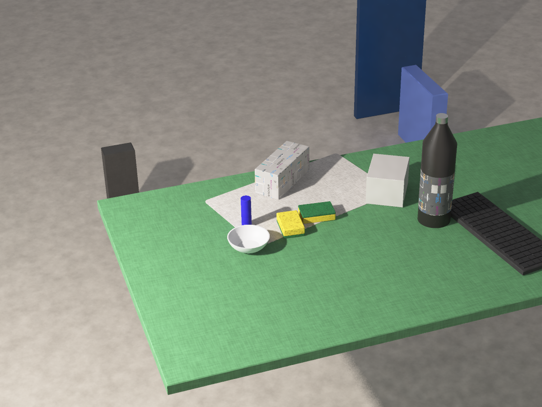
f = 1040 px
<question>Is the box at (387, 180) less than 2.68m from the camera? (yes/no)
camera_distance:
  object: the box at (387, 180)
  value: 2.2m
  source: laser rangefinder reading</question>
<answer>yes</answer>
